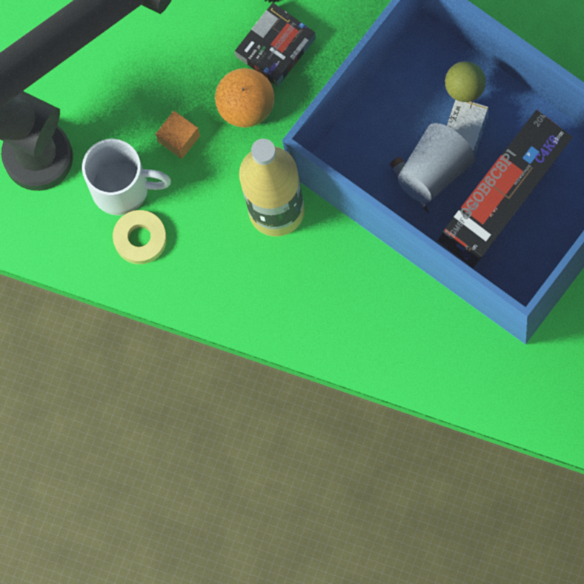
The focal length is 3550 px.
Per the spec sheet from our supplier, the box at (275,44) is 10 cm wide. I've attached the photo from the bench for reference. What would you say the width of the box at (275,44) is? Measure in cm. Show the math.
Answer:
Physical size ≈ 10.0 cm (from the question)
There's nothing to calculate: the width is 10.0 cm.
